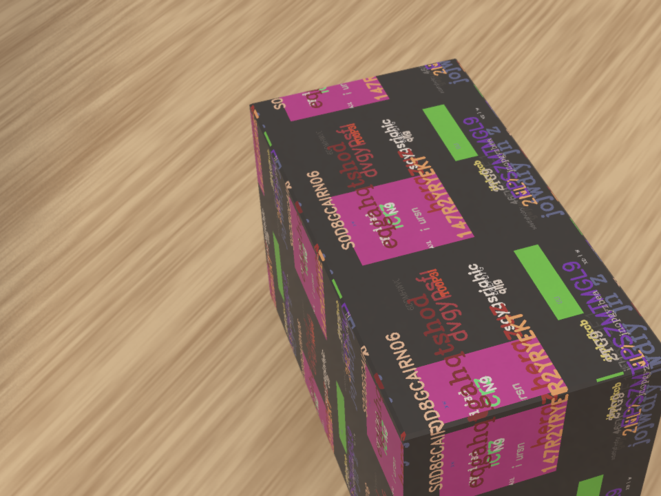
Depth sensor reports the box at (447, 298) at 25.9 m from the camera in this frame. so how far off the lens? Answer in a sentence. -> 25.9 m can't be right. It looks like about 25.9 cm.
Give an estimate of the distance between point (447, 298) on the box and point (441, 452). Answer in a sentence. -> That's roughly 3.8 cm.
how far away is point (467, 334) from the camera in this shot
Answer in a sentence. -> Its depth is about 25.1 cm.
